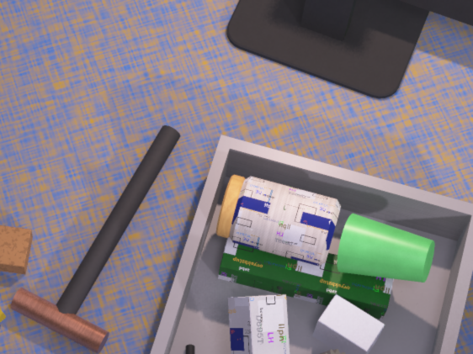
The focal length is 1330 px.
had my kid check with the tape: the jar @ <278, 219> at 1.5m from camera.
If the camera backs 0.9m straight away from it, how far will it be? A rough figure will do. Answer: 2.4m
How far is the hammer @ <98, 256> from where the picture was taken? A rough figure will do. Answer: approximately 1.6m
